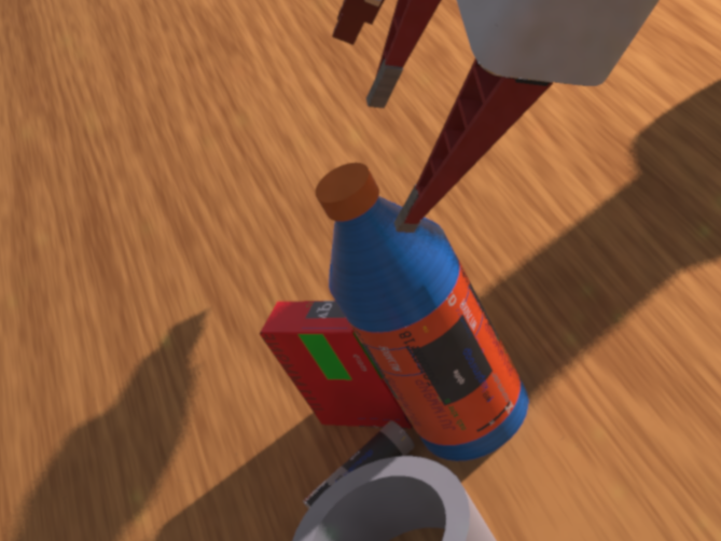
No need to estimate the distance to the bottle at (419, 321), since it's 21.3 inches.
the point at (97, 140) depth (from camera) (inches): 40.6
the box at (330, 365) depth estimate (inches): 24.2
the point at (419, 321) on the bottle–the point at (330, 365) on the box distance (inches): 3.5
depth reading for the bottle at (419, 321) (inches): 21.3
